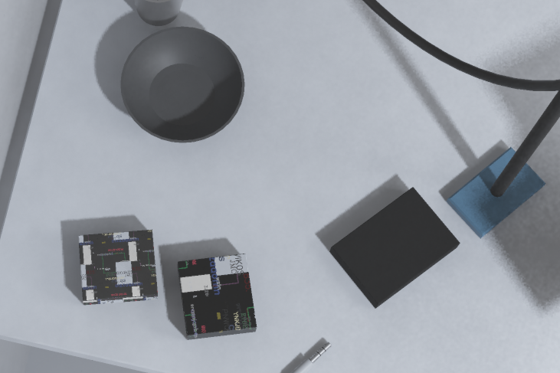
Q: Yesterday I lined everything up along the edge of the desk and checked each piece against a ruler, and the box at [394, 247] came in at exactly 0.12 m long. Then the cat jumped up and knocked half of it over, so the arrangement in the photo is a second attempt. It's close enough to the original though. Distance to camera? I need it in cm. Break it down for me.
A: Actual span = 12.0 cm (from the question)
Endpoints: (351, 278), (436, 215)
Span in the image = sqrt((436 - 351)**2 + (278 - 215)**2) = 106 px
Focal length ~ 1580 px
Depth = focal length * actual span / span in the image = 1580 * 12.0 / 106 = 178.9 cm
